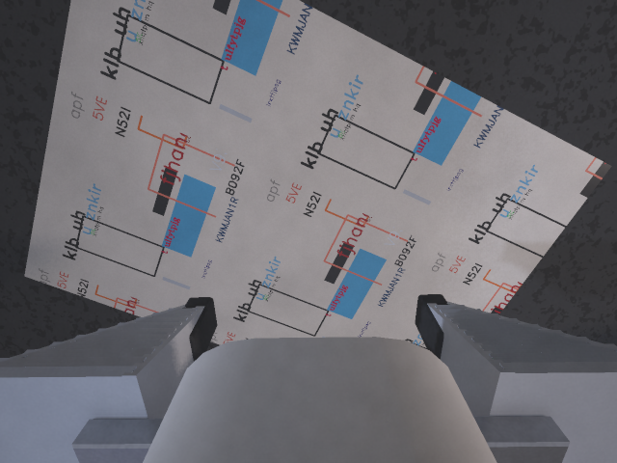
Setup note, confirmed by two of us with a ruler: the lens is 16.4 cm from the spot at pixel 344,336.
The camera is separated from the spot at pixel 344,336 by 16.4 cm.
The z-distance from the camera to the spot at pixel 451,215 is 14.2 cm.
